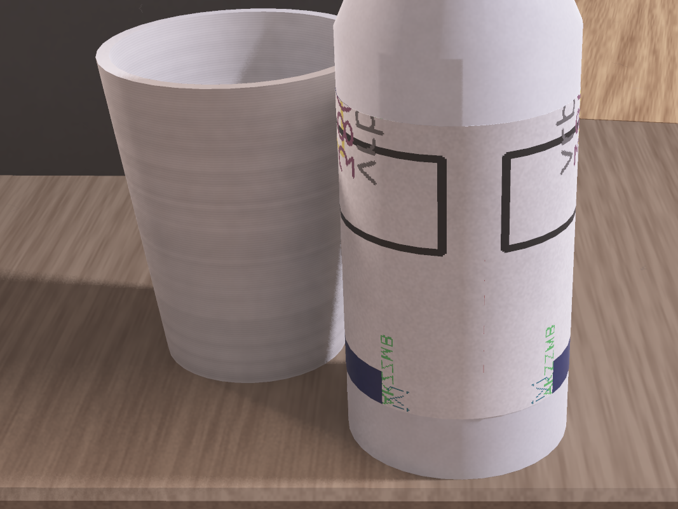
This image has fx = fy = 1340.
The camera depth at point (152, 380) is 32.7 cm.
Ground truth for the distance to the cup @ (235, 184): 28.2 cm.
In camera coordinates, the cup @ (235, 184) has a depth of 28.2 cm.
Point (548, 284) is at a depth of 26.1 cm.
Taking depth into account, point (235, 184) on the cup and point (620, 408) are 9.8 cm apart.
